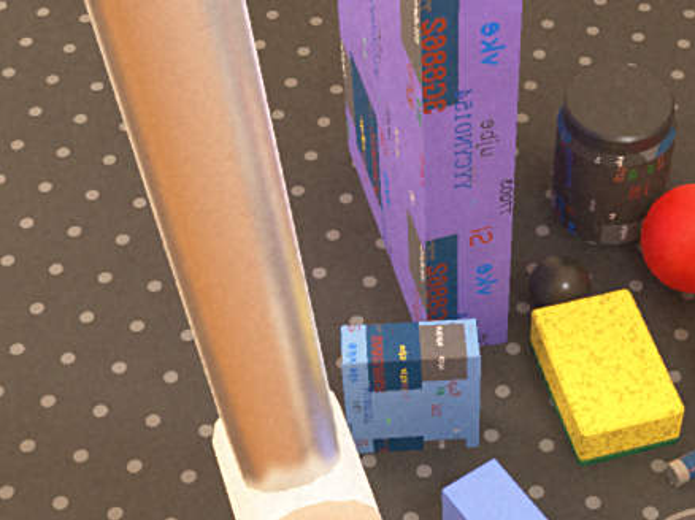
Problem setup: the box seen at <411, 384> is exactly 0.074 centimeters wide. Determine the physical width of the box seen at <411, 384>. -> About 7.6 centimeters, going by the photo. Is 0.074 centimeters a typo?
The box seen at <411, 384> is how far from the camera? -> 87.6 centimeters
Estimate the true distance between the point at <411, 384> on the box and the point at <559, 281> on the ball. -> 13.7 centimeters
